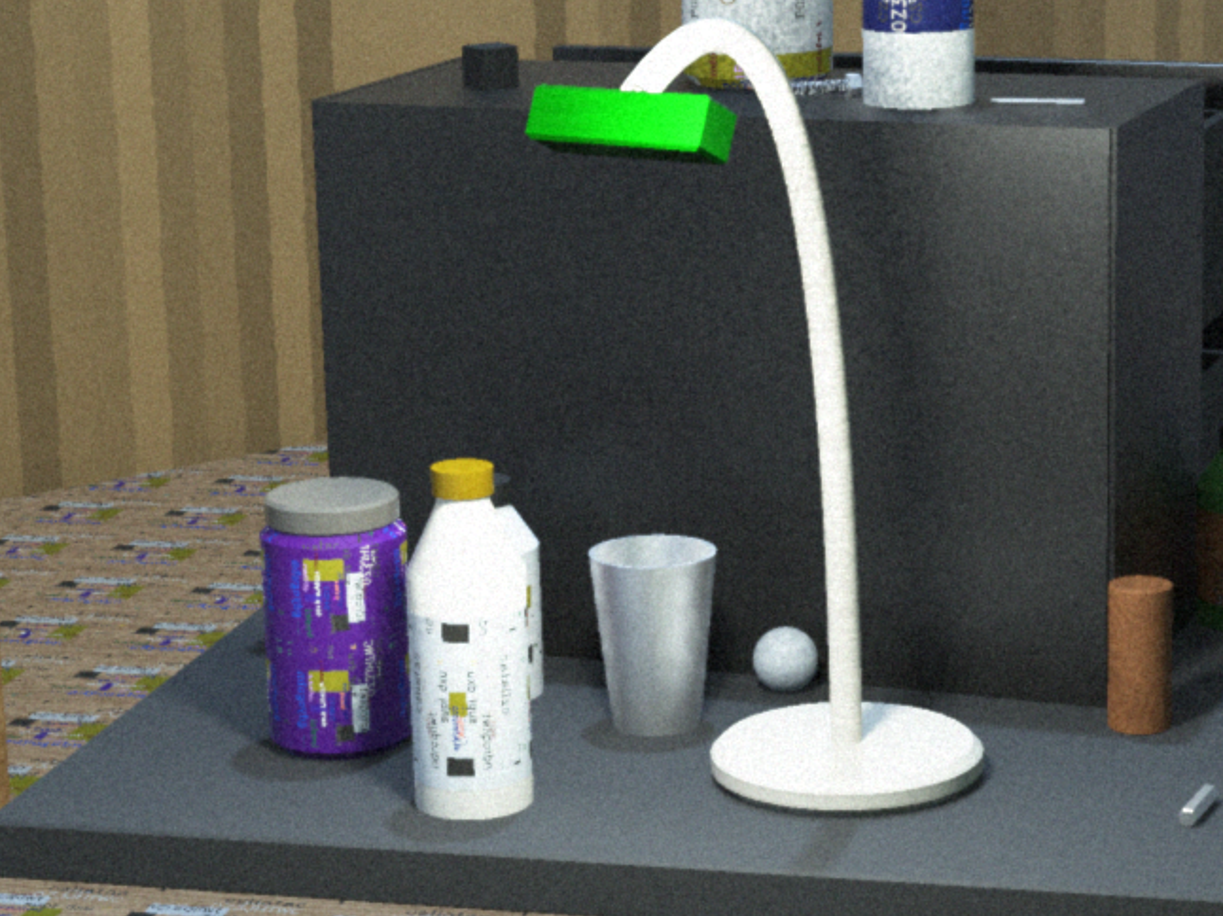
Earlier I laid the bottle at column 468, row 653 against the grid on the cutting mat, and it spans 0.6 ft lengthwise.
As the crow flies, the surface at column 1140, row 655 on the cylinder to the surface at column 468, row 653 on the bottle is 1.2 ft.
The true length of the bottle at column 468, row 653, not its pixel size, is 0.6 ft.
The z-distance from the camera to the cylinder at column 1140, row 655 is 6.2 ft.
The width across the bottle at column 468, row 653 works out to 0.2 ft.
